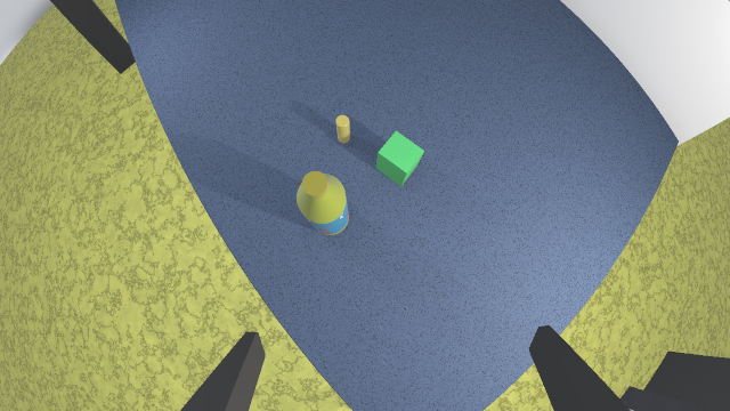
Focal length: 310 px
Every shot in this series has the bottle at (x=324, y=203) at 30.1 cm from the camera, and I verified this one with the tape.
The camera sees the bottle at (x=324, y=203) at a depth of 30.1 cm.
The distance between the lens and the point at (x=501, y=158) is 45.9 cm.
